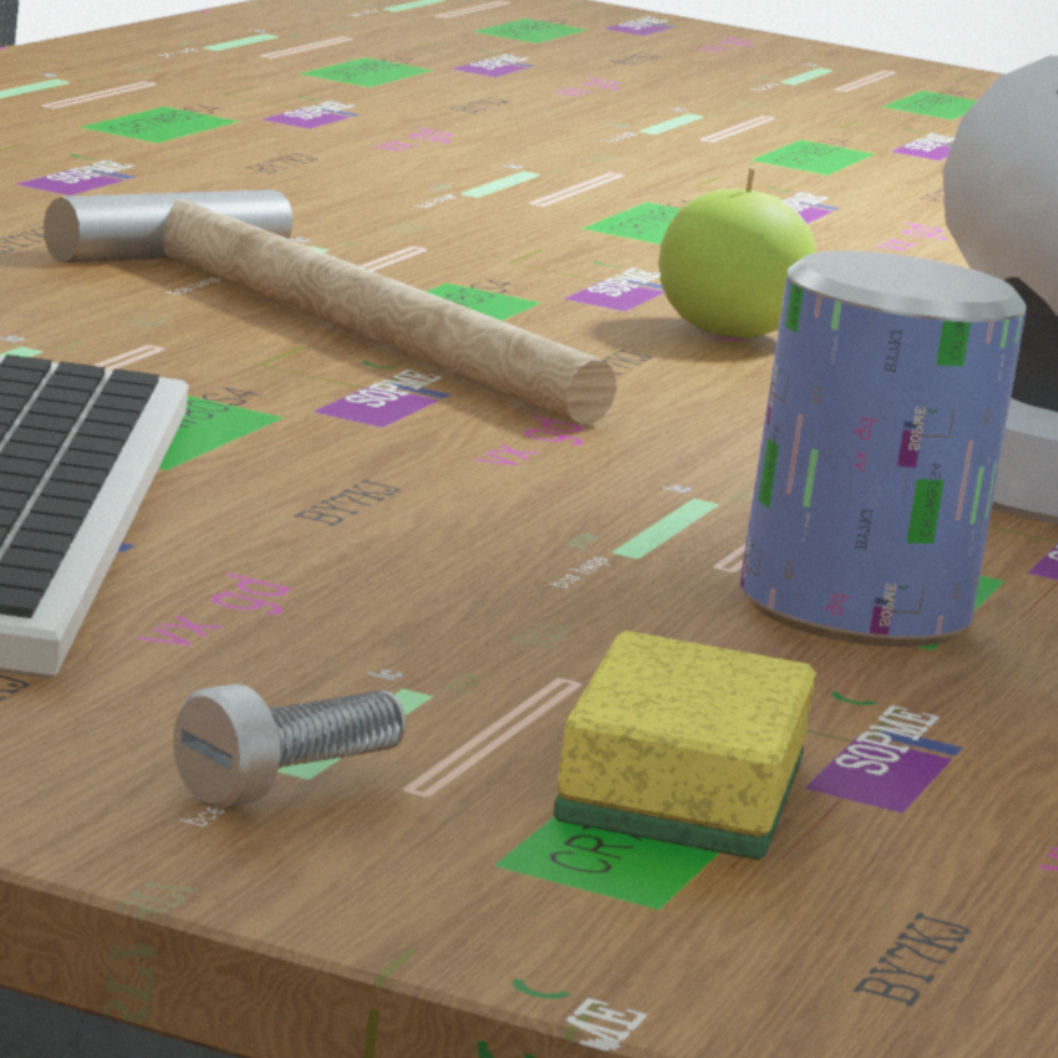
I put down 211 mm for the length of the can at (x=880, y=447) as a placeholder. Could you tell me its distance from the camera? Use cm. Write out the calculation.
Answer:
Physical size ≈ 12.3 cm
Endpoints: (848, 641), (912, 256)
Size in pixels = sqrt((912 - 848)^2 + (641 - 256)^2) = 390 px
Focal length ≈ 3700 px
Distance from the camera = focal length * physical size / size in pixels = 3700 * 12.3 / 390 = 116.7 cm
